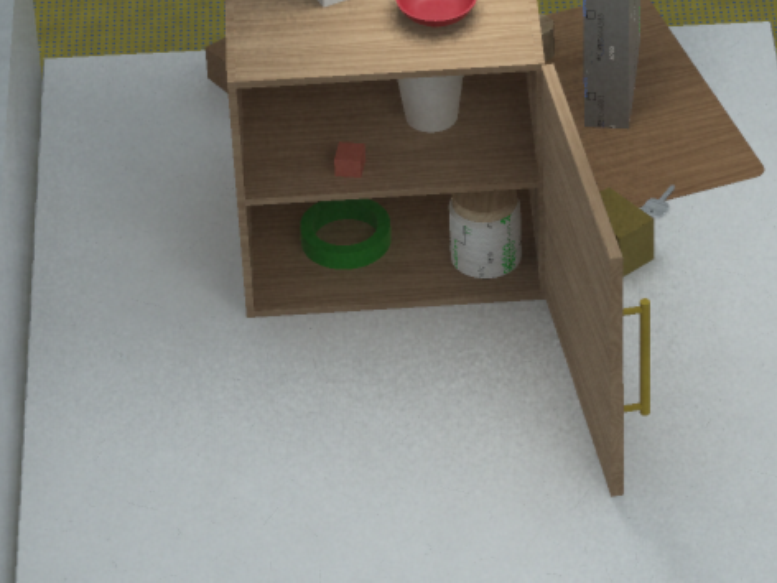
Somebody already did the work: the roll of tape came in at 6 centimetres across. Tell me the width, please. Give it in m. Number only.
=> 0.06
